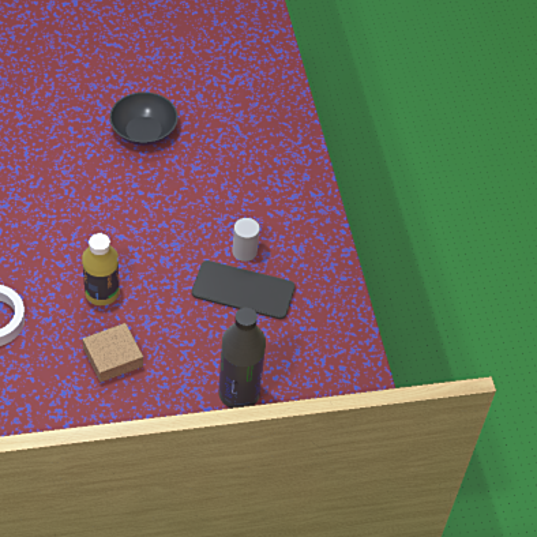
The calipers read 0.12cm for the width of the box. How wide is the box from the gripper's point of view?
I think there's been a mix-up: it looks like 7cm, not 0.12cm.
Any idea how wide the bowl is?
11cm
